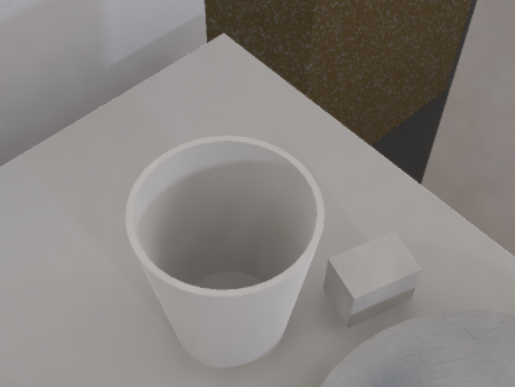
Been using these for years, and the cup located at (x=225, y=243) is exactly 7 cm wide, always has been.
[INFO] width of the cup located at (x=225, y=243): 7 cm
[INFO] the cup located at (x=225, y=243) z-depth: 34 cm
